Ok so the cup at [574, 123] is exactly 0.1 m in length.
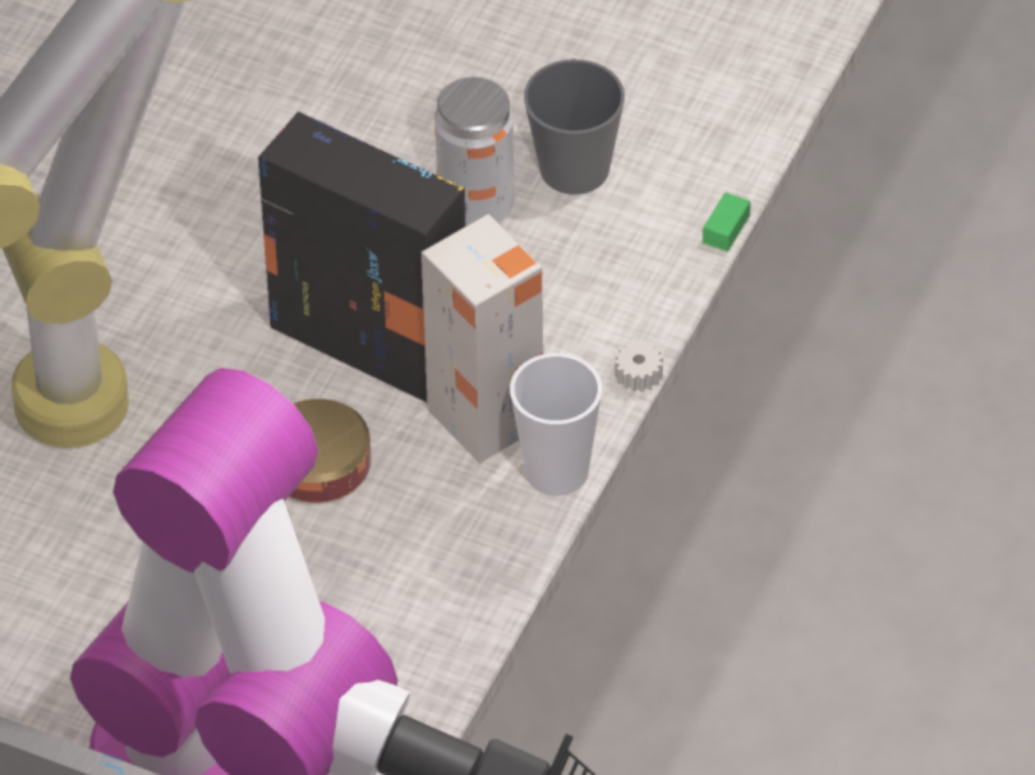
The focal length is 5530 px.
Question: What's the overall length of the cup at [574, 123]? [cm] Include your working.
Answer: True size = 10.0 cm, as given
Answer: 10.0 cm
